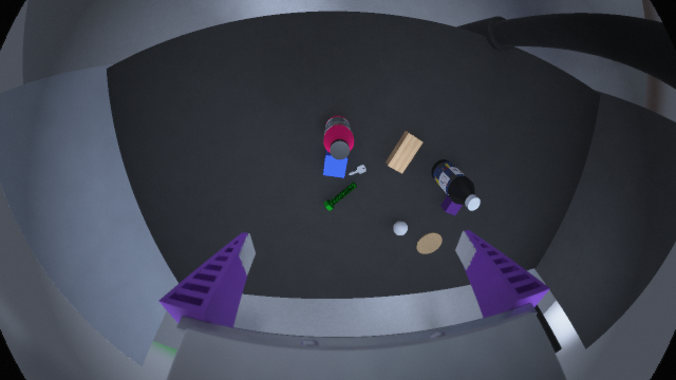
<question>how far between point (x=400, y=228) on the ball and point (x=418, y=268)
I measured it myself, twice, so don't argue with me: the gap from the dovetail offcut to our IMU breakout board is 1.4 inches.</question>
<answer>9.4 inches</answer>
